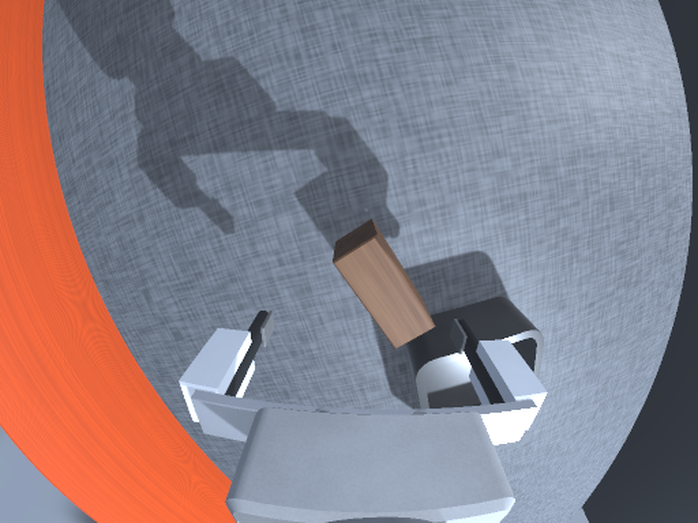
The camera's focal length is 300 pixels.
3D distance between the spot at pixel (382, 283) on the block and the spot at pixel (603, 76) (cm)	28
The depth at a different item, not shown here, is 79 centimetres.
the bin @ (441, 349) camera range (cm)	20
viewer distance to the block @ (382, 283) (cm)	18
